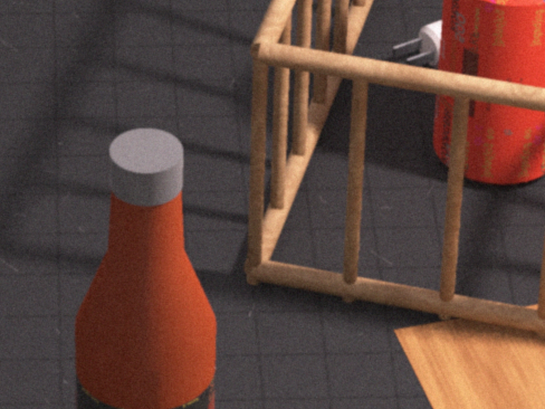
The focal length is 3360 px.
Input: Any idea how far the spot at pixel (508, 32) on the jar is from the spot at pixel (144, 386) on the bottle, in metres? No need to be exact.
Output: 0.3
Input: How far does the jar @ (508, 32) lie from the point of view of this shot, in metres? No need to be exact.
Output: 1.7
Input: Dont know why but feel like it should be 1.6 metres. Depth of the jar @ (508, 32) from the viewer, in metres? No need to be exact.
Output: 1.7
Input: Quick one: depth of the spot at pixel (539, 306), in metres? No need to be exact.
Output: 1.6
